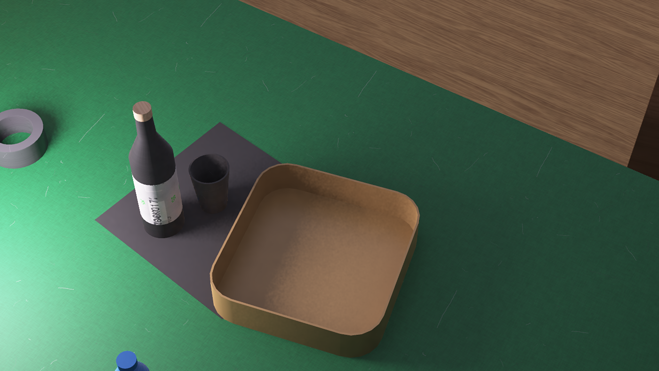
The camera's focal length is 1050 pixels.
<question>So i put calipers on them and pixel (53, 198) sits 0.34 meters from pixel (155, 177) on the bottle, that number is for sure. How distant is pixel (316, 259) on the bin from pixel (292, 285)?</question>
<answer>Straight line: 0.08 meters.</answer>
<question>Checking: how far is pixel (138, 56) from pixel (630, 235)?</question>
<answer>It comes to 1.23 meters.</answer>
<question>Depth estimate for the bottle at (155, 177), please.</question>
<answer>The camera is 2.06 meters from the bottle at (155, 177).</answer>
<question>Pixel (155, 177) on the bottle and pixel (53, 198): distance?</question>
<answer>0.34 meters</answer>
